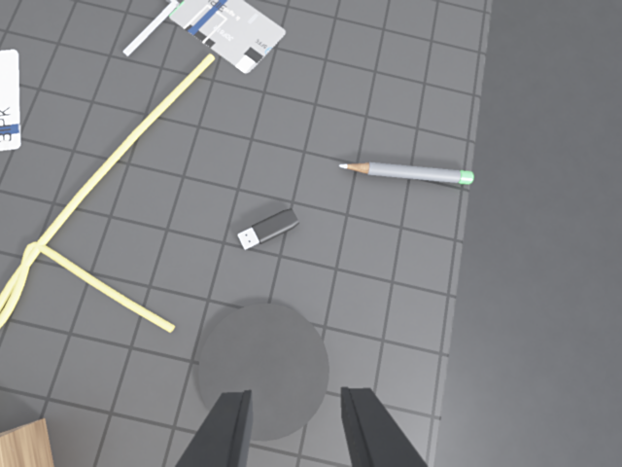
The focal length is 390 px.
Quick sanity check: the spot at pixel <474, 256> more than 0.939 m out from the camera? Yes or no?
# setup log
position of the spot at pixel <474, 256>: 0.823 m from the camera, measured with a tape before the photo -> No.
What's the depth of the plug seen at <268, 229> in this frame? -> 0.225 m.
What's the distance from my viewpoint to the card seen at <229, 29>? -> 0.257 m.
